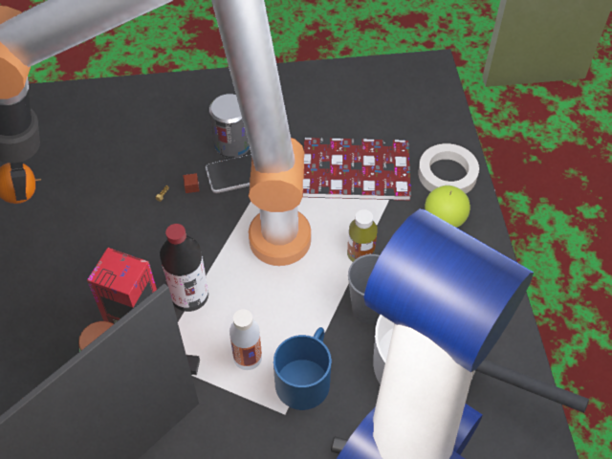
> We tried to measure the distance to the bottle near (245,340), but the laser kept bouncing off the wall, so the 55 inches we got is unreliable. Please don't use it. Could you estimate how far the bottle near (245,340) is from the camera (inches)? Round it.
51
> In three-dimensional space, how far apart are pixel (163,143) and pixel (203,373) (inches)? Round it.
20
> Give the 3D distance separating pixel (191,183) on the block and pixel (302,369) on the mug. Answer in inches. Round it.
17
